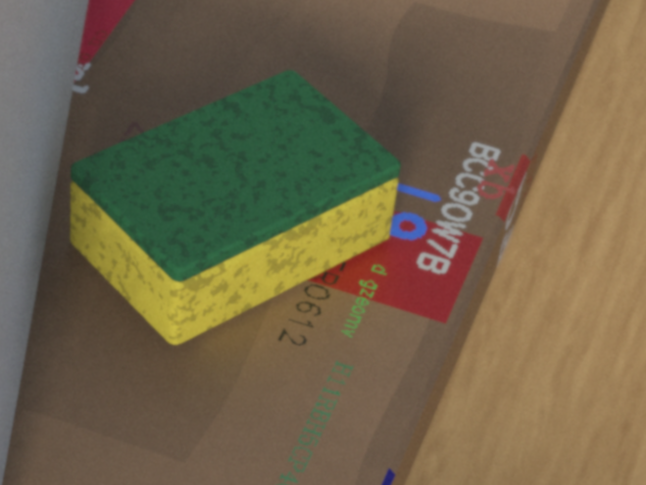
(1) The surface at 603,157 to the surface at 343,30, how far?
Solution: 1.424 m
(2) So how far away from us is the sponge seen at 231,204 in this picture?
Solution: 0.612 m
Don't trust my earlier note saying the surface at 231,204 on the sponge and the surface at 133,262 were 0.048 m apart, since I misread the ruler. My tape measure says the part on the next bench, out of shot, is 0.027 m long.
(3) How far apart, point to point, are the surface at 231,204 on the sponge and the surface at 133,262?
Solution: 0.034 m
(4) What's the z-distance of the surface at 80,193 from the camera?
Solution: 0.62 m
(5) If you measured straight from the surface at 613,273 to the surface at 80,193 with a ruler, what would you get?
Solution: 1.428 m
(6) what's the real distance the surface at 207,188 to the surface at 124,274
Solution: 0.036 m
